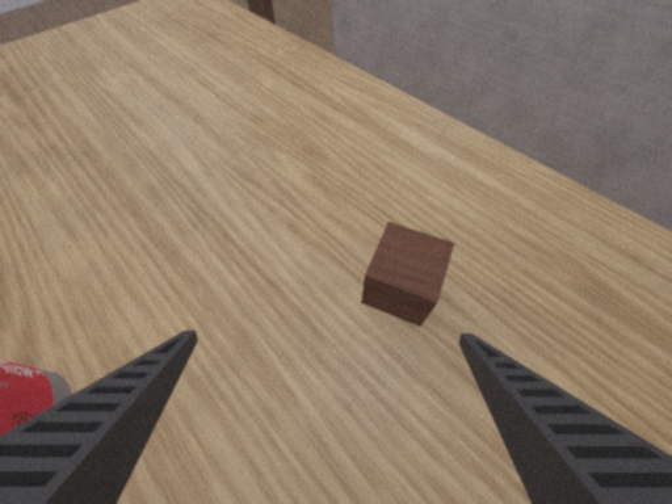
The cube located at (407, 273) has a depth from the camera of 181 mm.
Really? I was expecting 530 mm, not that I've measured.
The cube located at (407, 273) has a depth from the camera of 181 mm.
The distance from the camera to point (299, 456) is 171 mm.
